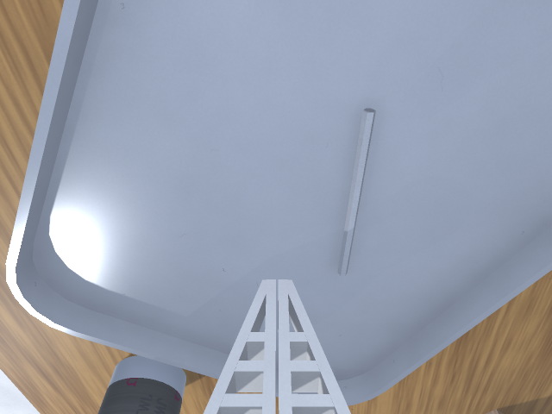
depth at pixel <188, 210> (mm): 170
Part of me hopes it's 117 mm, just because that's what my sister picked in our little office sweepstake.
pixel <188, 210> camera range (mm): 170
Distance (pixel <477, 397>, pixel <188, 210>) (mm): 246
